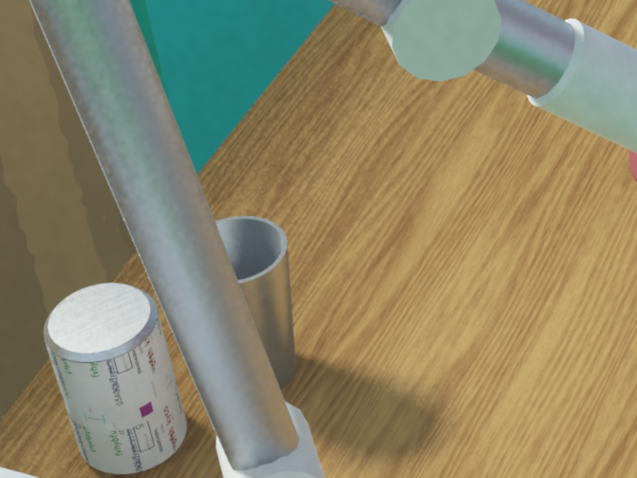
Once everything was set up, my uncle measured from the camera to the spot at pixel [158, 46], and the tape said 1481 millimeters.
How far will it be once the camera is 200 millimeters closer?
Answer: 1281 millimeters.
